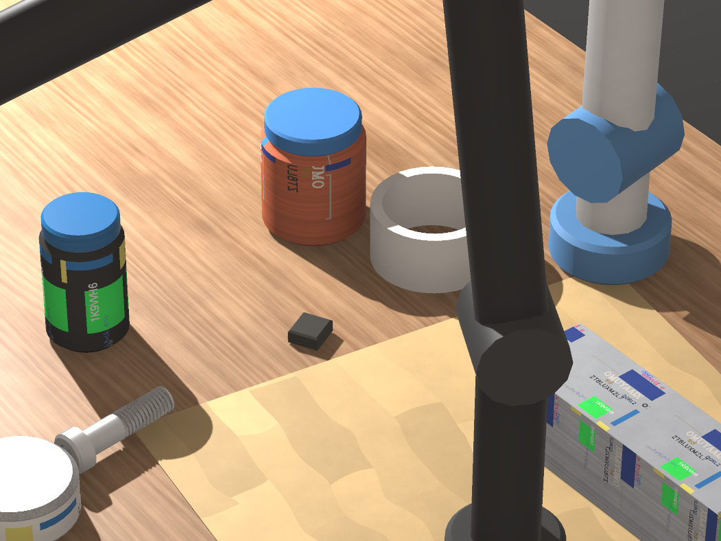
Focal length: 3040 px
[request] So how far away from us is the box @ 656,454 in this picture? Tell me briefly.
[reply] The box @ 656,454 sits 198 cm from the camera.
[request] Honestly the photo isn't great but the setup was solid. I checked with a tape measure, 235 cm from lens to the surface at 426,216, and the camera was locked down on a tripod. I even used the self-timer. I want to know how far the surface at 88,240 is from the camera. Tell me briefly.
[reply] Measured from the camera, the surface at 88,240 is 216 cm away.
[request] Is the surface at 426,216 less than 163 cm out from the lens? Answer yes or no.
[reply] No.
